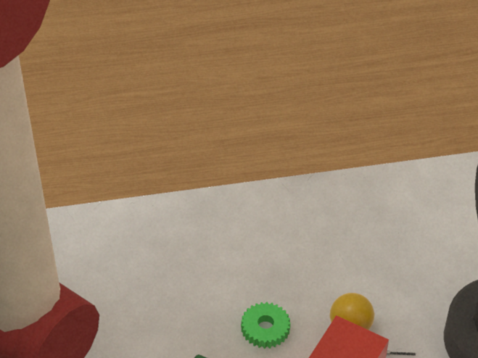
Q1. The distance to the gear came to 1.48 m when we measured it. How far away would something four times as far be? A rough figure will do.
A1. 5.92 m.

